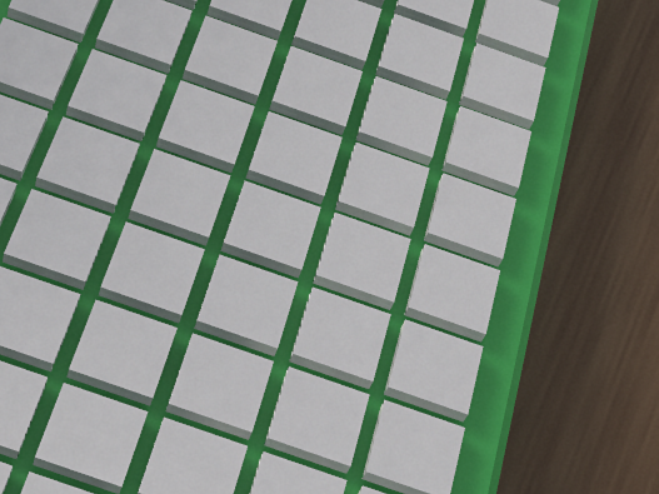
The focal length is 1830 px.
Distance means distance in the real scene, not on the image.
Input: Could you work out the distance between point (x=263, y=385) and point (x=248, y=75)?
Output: 7.3 cm
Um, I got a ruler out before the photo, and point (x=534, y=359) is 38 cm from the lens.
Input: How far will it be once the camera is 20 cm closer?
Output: 18 cm
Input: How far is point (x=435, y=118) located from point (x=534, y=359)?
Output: 5.5 cm
